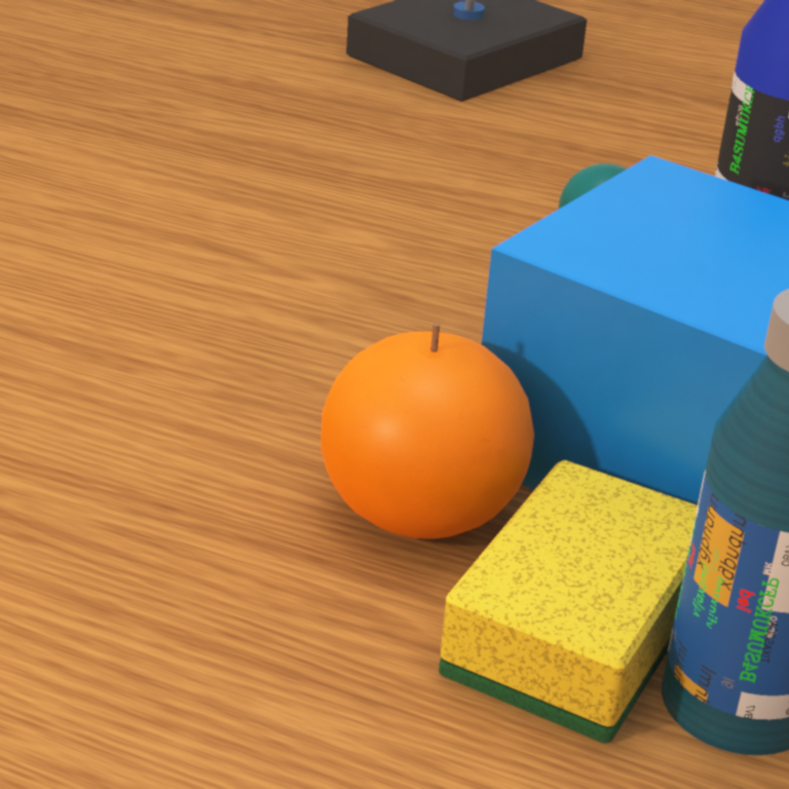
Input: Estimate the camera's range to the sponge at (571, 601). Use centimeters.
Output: 49.8cm
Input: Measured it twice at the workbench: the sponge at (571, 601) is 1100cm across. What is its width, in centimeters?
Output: Roughly 6.5cm. The 1100cm figure must have the wrong number or unit.
